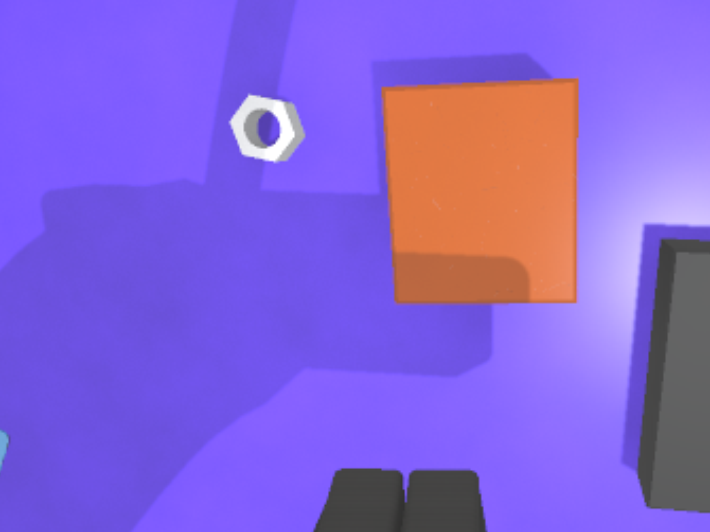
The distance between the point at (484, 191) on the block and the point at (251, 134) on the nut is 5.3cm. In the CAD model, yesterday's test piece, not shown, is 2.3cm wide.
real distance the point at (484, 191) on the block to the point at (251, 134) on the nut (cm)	5.3
